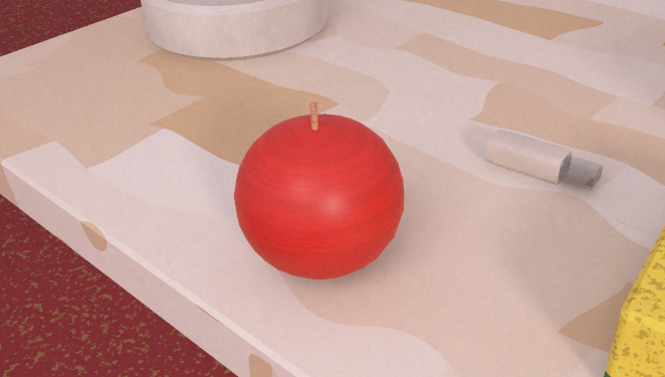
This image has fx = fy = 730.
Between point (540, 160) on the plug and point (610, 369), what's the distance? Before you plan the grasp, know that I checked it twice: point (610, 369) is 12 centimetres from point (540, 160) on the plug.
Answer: 12 centimetres
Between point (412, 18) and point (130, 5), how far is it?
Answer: 242.6 centimetres
